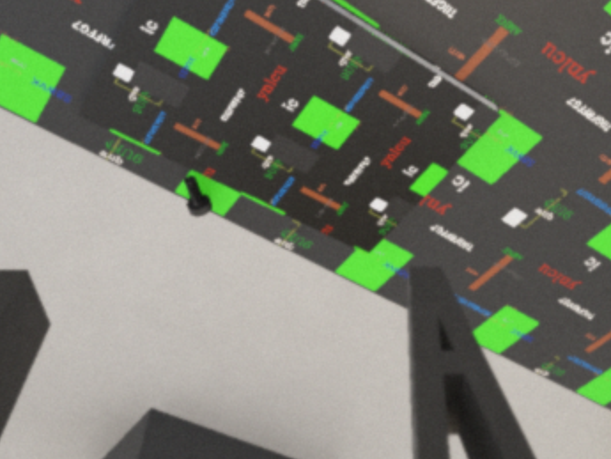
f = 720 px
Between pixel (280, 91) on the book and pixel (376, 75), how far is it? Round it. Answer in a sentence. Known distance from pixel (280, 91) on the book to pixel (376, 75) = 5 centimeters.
You said it's 5 centimeters.
